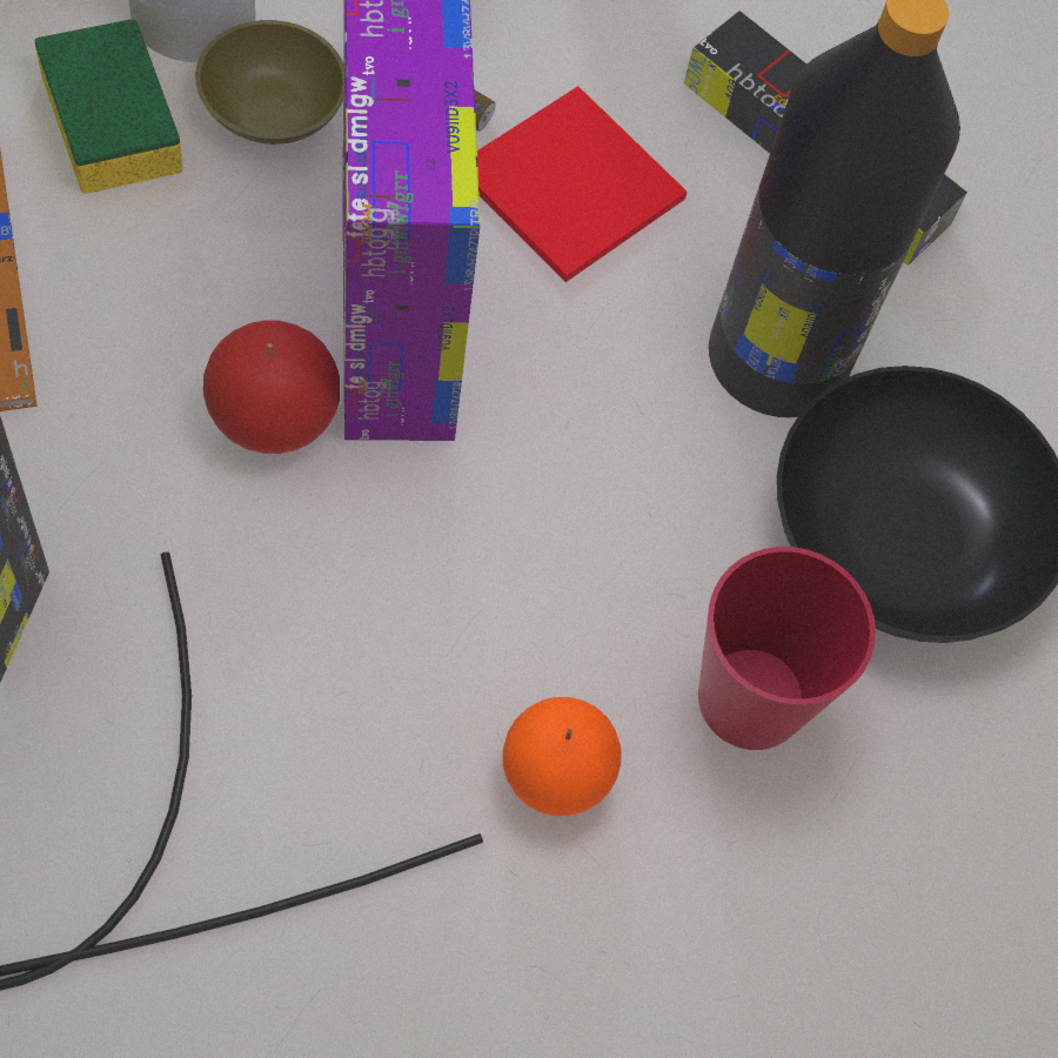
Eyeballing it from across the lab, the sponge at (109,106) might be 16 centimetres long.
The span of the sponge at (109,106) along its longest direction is 10 centimetres.
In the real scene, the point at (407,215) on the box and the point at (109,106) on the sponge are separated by 31 centimetres, point to point.
